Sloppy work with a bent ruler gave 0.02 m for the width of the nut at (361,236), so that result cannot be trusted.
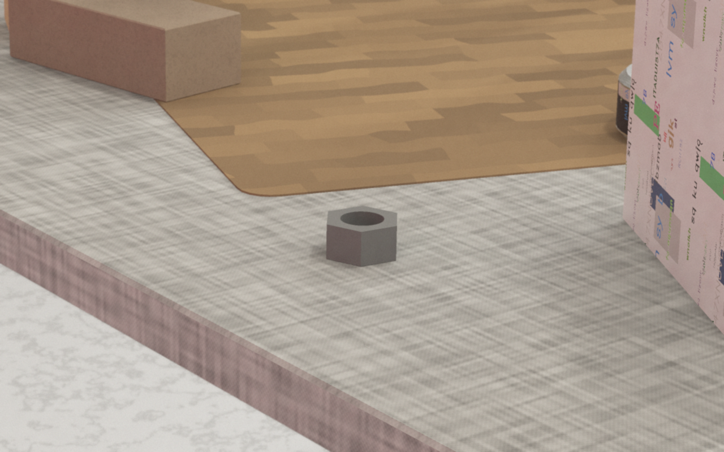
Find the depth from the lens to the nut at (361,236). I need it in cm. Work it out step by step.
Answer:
Actual size ≈ 3.2 cm
Edges: (326, 236), (396, 236)
Size in the image = 396 - 326 = 70 px
Focal length ≈ 2150 px
Depth = focal length * actual size / size in the image = 2150 * 3.2 / 70 = 98.3 cm
